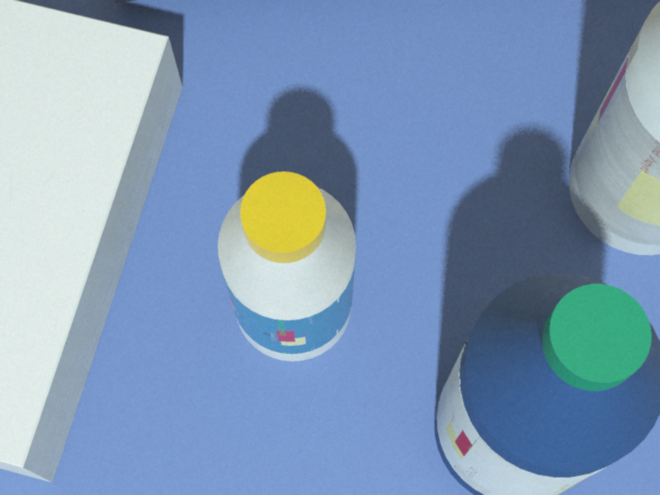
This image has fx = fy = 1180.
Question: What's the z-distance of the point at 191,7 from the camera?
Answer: 58 cm.

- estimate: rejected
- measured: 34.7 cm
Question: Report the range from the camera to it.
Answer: 34.7 cm.

